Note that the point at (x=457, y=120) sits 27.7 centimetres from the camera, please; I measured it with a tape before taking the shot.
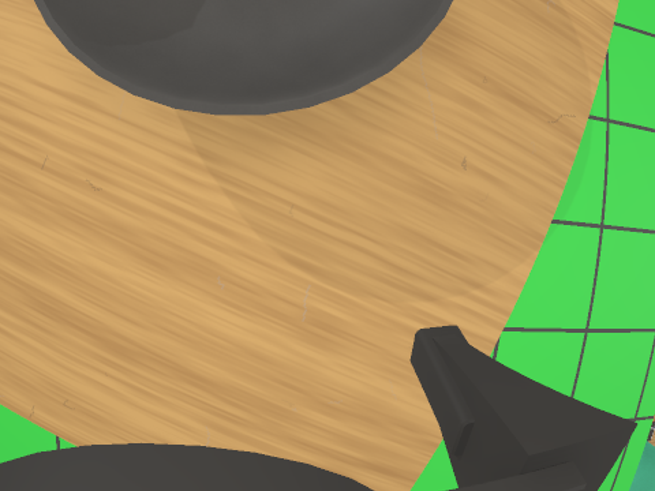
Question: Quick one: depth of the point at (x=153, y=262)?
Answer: About 26.8 centimetres.

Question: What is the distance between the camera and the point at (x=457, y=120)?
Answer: 27.7 centimetres.

